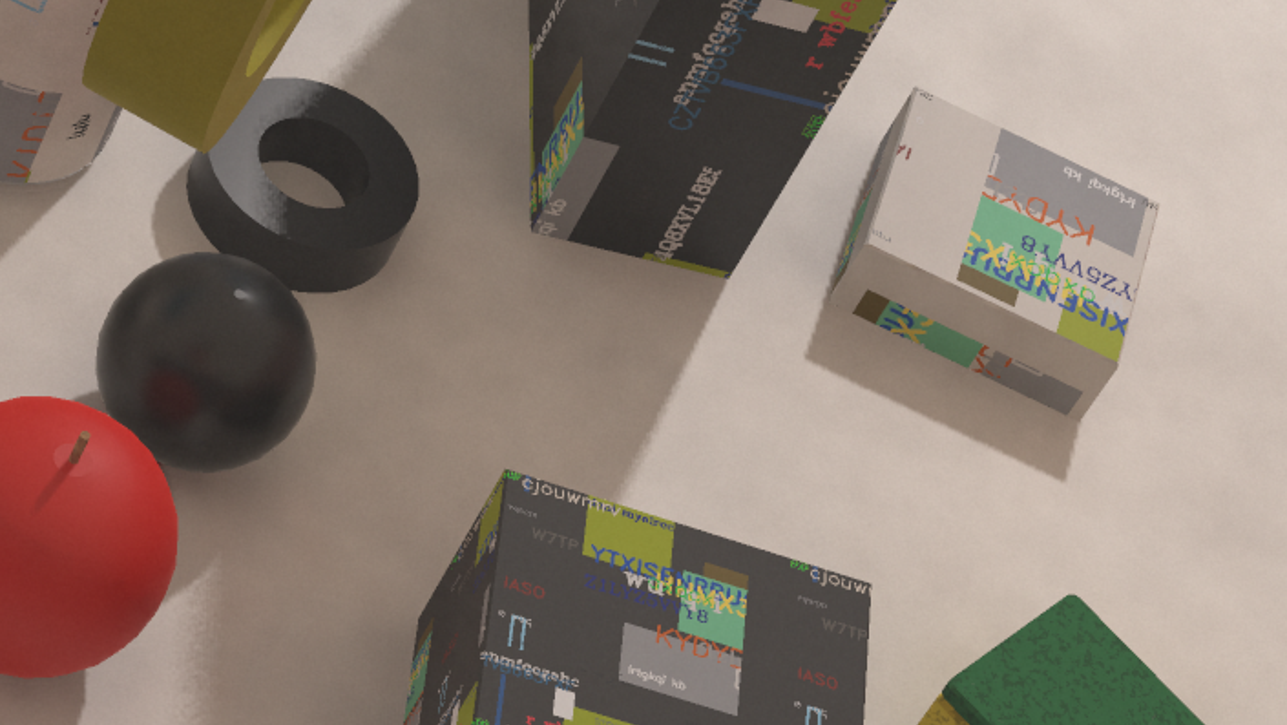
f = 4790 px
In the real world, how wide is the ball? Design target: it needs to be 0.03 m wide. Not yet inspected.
0.06 m

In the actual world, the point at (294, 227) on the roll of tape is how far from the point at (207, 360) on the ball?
0.09 m

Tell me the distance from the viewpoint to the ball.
1.21 m

